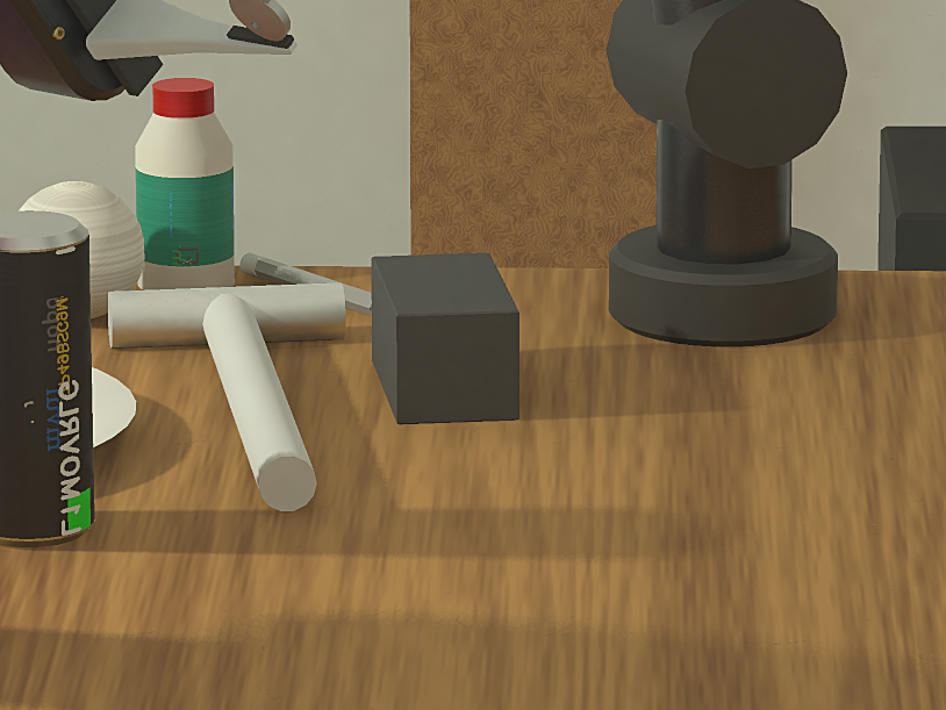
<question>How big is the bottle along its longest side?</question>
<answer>0.1 metres</answer>
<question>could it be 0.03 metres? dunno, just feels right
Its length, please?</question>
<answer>0.1 metres</answer>
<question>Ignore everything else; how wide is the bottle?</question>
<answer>0.05 metres</answer>
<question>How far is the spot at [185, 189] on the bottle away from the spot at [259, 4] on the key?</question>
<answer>0.71 metres</answer>
